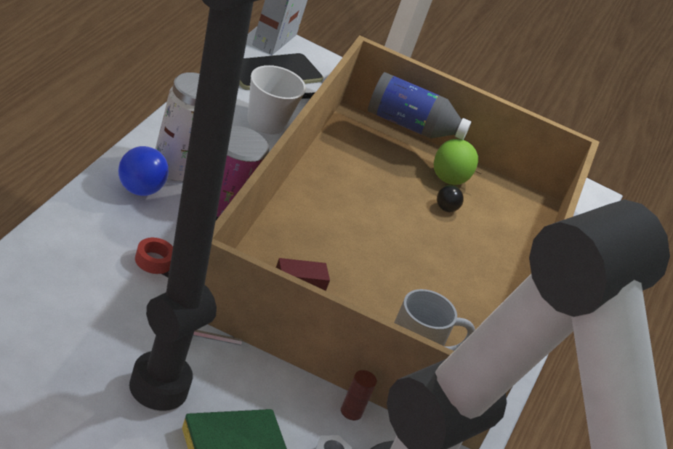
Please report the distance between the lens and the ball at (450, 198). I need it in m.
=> 1.901
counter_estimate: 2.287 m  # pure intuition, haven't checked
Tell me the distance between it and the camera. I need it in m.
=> 1.901
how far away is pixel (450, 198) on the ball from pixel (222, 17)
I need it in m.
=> 0.758
